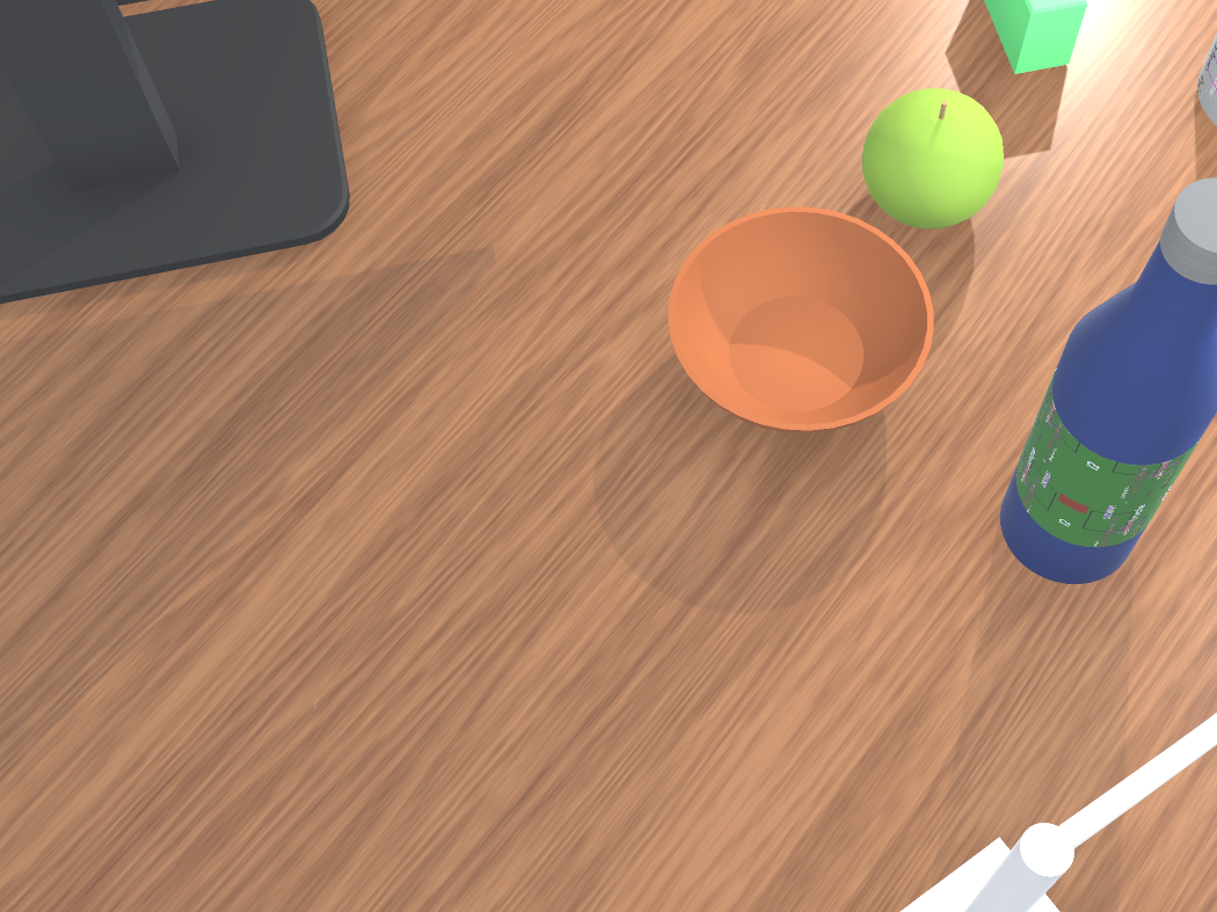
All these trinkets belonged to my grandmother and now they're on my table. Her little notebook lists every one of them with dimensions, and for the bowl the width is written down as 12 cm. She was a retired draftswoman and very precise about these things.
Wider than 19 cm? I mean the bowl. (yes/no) no
